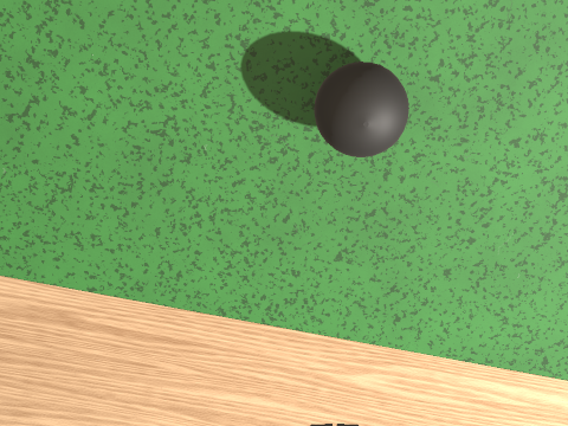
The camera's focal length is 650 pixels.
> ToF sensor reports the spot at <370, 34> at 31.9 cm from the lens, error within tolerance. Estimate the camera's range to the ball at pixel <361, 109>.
29 cm
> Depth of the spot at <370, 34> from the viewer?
31.9 cm
